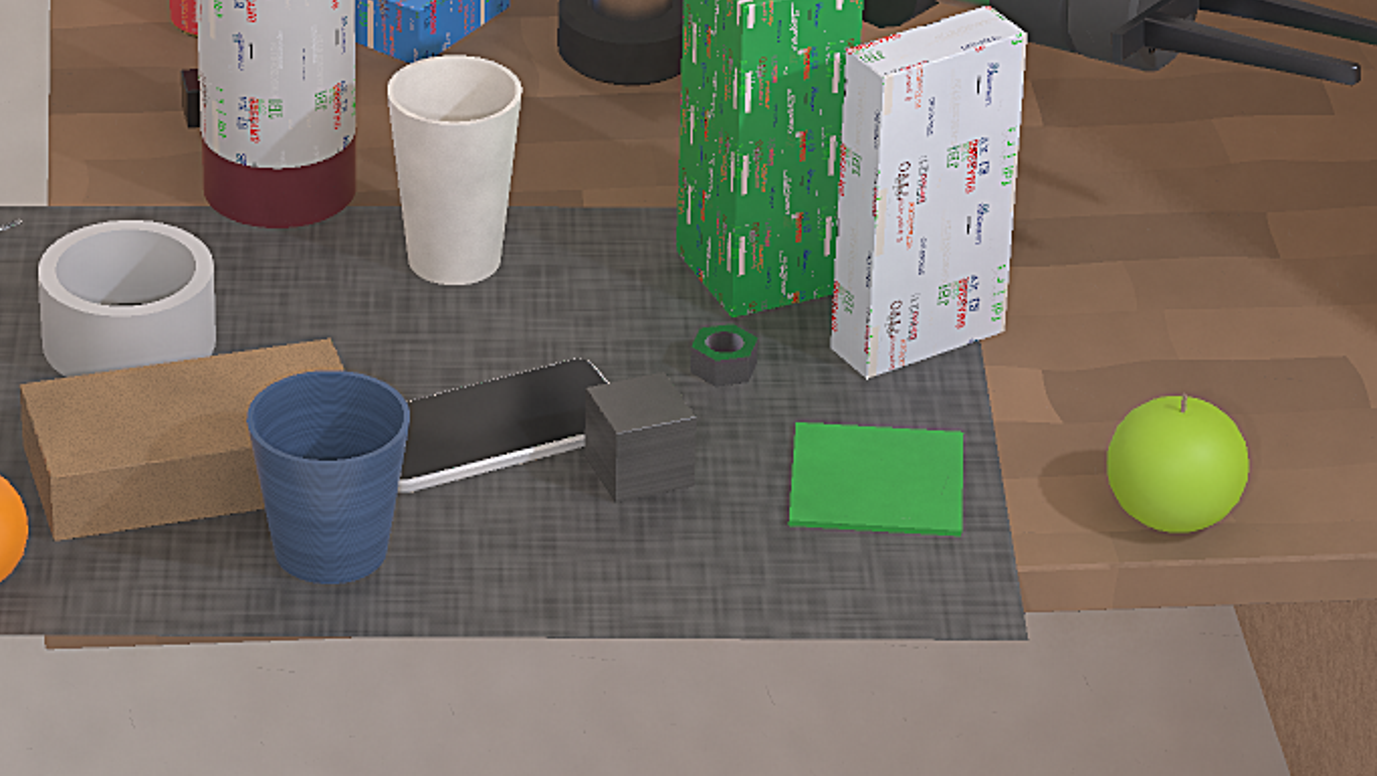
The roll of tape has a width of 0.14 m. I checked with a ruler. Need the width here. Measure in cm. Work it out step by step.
True size ≈ 14.0 cm (given)
Answer: 14.0 cm
